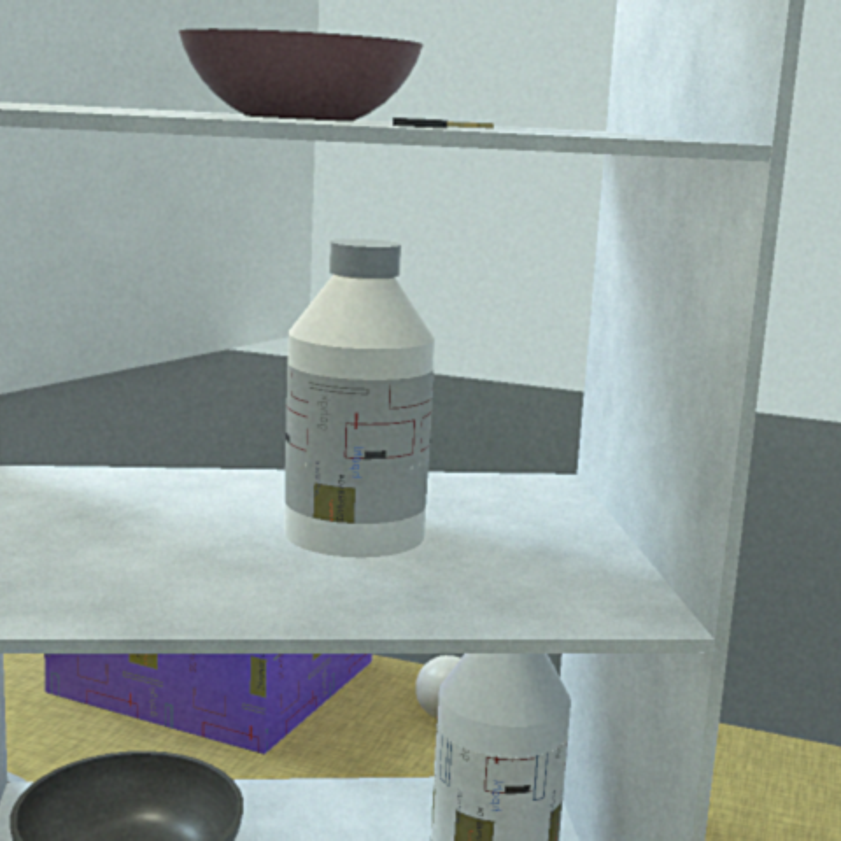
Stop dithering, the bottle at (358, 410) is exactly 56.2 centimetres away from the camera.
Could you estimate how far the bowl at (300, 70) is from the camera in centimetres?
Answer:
50.6 centimetres
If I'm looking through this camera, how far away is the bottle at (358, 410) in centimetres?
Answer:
56.2 centimetres
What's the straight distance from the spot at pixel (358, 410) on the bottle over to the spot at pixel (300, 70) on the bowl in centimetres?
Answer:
15 centimetres
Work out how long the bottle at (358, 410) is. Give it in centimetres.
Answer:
14.6 centimetres
